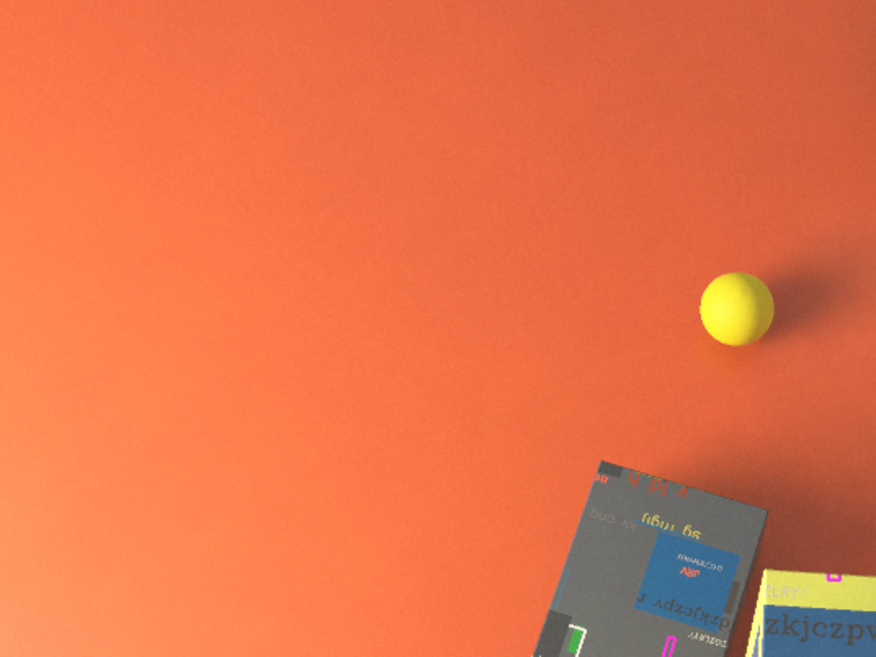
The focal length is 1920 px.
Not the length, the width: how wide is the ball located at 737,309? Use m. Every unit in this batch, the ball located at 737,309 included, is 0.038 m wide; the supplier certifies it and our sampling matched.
0.038 m.
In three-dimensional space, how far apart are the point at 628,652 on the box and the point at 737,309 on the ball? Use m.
Roughly 0.201 m.
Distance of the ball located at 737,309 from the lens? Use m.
Roughly 1.009 m.
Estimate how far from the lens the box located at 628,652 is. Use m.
Roughly 0.905 m.
